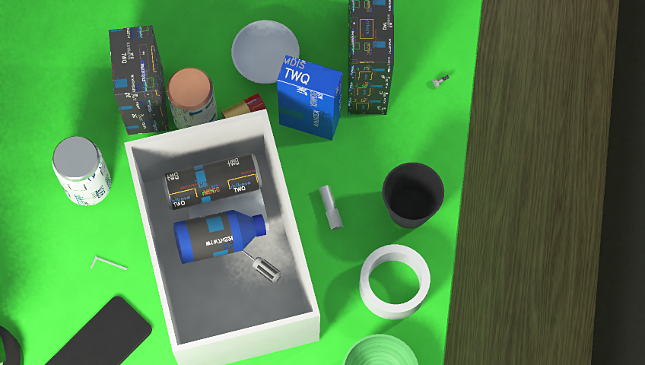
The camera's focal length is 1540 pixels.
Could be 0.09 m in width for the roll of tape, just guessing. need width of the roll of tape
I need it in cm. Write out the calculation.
Distance from the camera: about 218.1 cm
Opposite edges: (361, 271), (427, 293)
Apparent size = sqrt((427 - 361)^2 + (293 - 271)^2) = 70 px
Real size = distance from the camera * apparent size / focal length = 218.1 * 70 / 1540 = 9.9 cm
